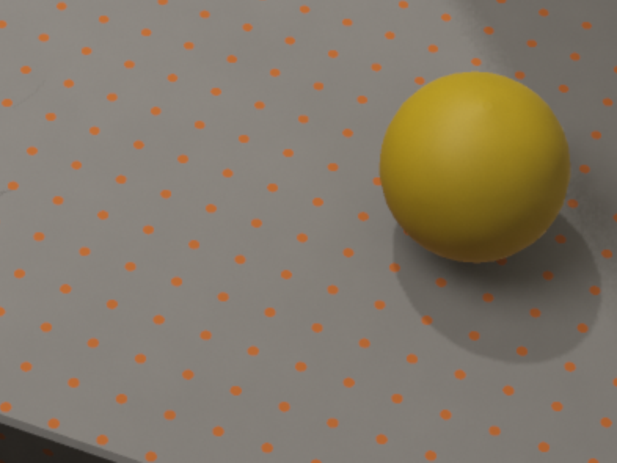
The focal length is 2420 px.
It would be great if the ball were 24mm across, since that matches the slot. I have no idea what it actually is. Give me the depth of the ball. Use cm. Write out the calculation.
Real span ≈ 6.5 cm
Endpoints: (380, 167), (569, 167)
Apparent span = 569 − 380 = 189 px
Distance from the camera = focal length × real span / apparent span = 2420 × 6.5 / 189 = 83.2 cm
